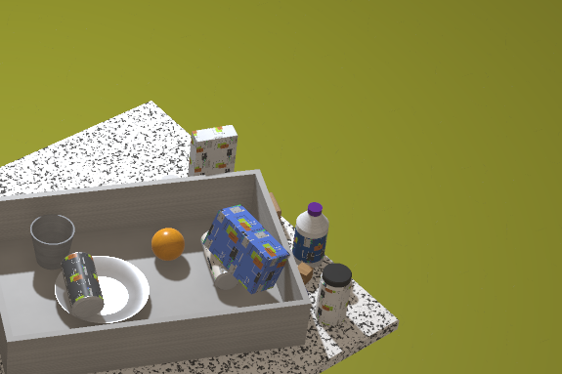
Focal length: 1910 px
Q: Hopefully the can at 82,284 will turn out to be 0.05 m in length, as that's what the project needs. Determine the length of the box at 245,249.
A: approx. 0.18 m
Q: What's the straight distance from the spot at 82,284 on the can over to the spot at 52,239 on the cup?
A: approx. 0.21 m
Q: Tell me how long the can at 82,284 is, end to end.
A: approx. 0.13 m
